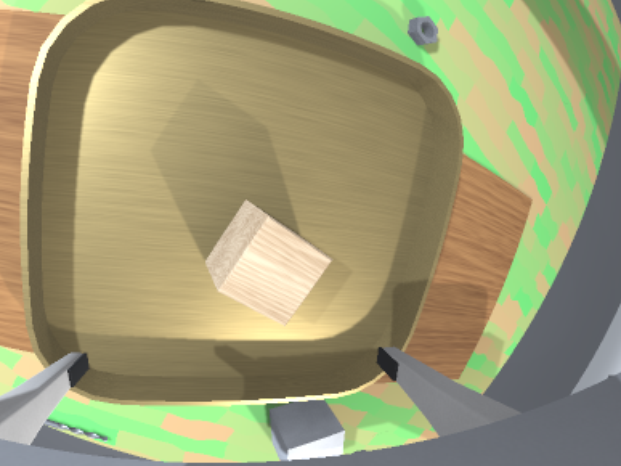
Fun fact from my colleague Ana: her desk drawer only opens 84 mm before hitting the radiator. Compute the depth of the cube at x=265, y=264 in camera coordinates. Roughly 168 mm from the viewpoint.
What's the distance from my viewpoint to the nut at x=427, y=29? 222 mm or so.
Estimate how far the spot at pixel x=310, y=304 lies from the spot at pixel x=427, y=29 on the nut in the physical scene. About 213 mm apart.
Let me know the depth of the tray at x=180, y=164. It's 179 mm away.
